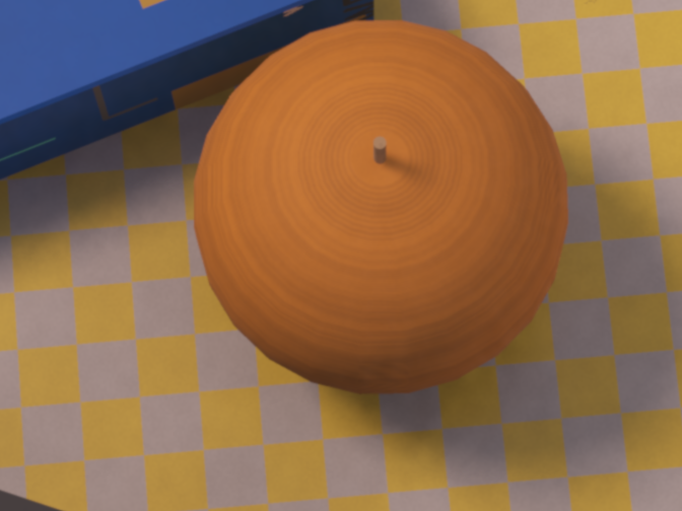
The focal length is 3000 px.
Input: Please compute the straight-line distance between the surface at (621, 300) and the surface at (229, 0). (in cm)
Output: 10.8 centimeters
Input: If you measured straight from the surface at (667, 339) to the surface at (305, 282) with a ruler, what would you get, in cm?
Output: 9.9 centimeters
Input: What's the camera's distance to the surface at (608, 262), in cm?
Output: 65.7 centimeters
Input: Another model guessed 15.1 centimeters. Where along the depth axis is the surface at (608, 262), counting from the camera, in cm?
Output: 65.7 centimeters
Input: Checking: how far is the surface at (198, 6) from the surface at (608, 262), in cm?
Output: 10.6 centimeters
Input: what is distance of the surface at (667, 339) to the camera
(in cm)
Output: 65.2 centimeters
